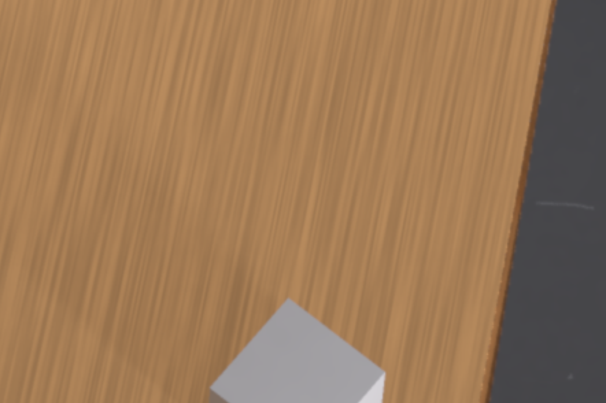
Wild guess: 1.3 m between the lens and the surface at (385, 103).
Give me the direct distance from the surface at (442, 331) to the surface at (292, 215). 0.05 m.
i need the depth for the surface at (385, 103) 1.45 m.
